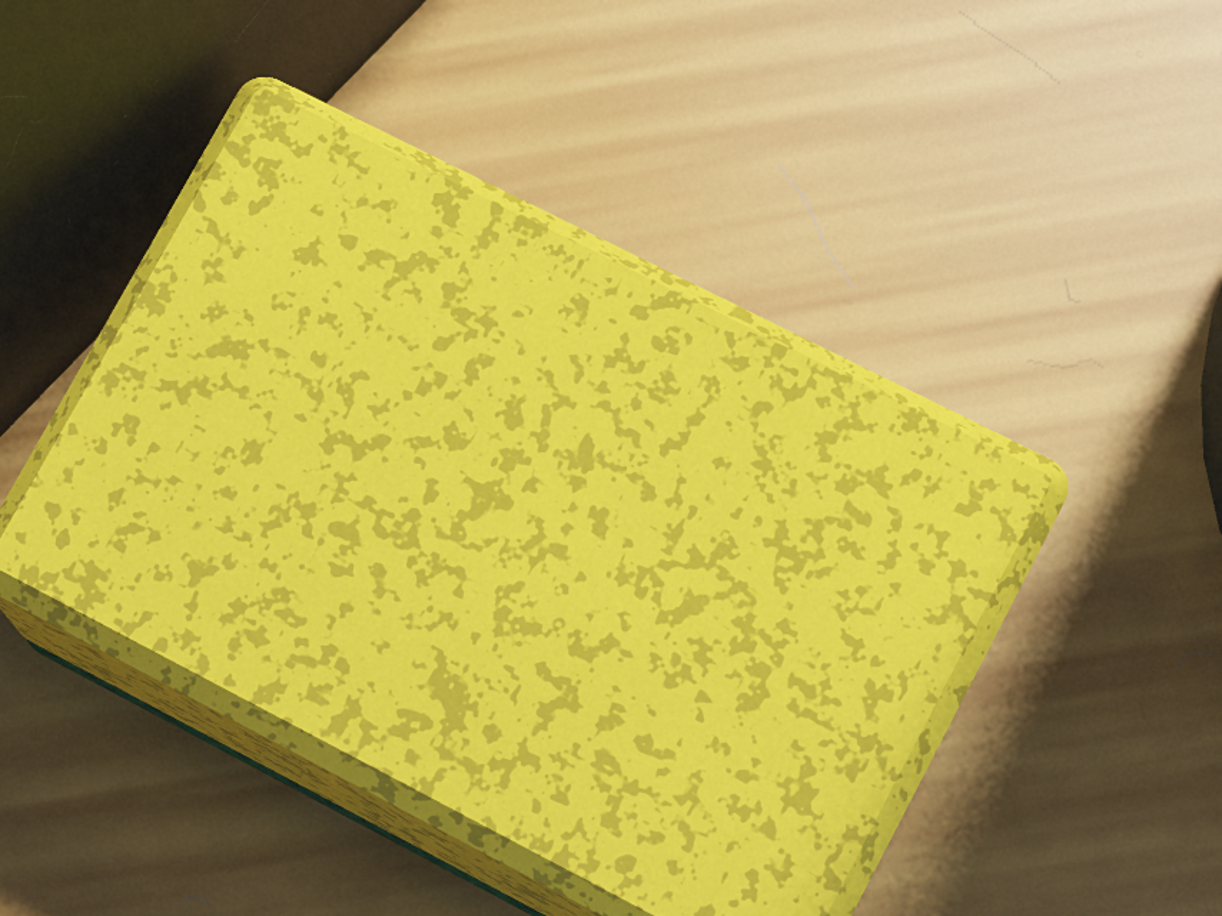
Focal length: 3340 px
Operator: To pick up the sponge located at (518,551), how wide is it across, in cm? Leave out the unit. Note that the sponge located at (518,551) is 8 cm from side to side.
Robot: 8
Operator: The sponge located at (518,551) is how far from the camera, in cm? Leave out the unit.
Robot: 40.2
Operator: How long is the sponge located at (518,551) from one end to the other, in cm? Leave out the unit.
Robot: 11.3
